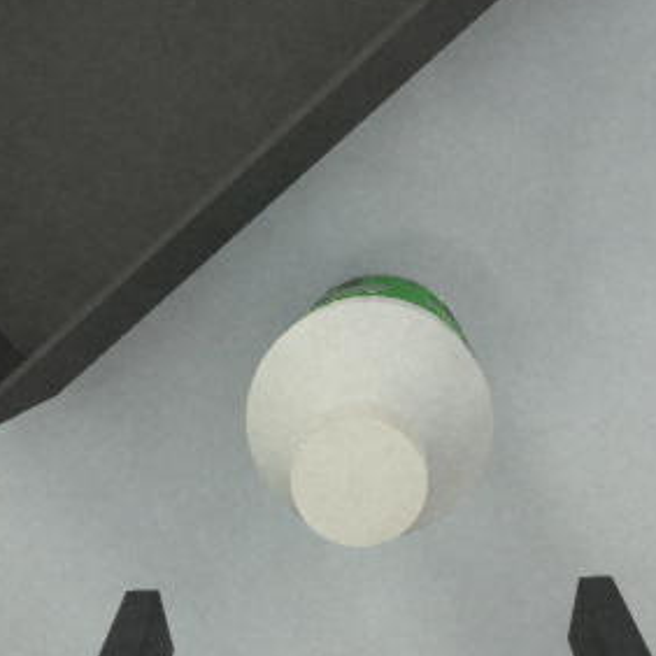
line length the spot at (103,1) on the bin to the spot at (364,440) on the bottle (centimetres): 21.6
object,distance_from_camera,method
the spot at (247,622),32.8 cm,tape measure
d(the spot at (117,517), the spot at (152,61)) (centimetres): 20.2
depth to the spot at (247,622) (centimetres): 32.8
